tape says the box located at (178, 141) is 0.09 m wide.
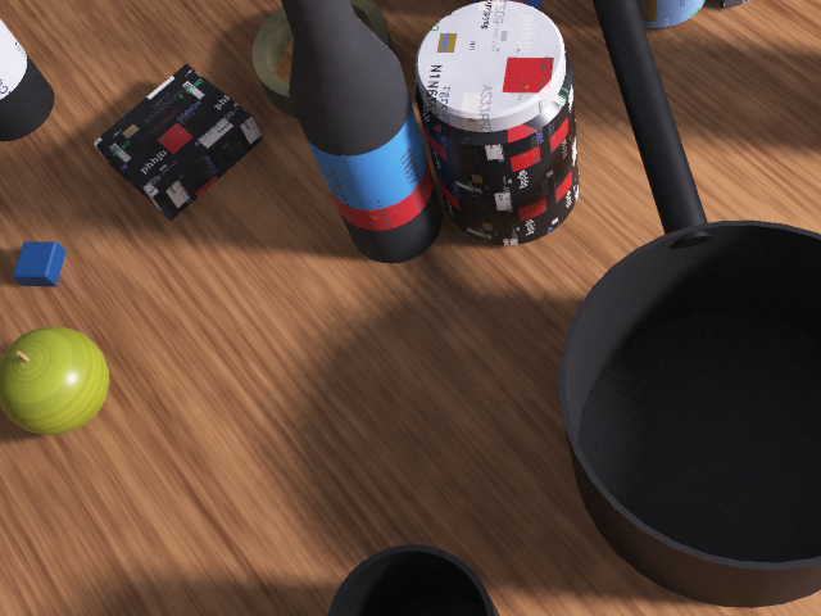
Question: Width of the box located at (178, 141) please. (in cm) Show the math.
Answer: Real span ~ 9.0 cm (as stated)
There's nothing to calculate: the width is 9.0 cm.
